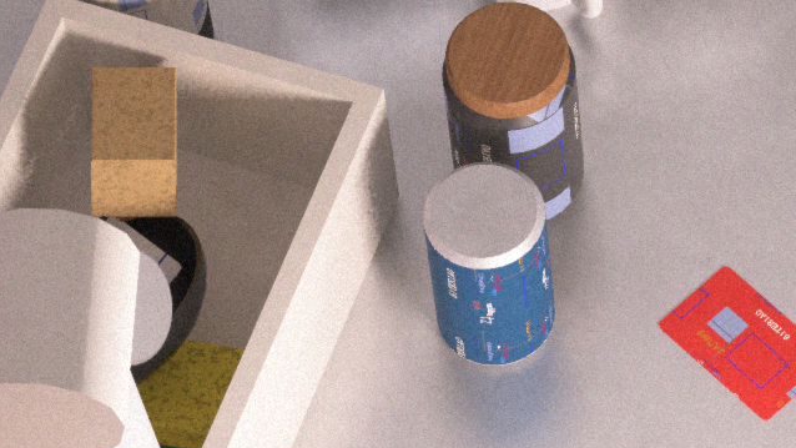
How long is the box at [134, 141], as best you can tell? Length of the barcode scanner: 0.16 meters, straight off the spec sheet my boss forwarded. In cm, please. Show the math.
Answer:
Depth ≈ 299.5 cm
Opposite edges: (133, 68), (133, 215)
Span in pixels = 215 - 68 = 147 px
Focal length ≈ 5410 px
Actual span = depth * span in pixels / focal length = 299.5 * 147 / 5410 = 8.1 cm
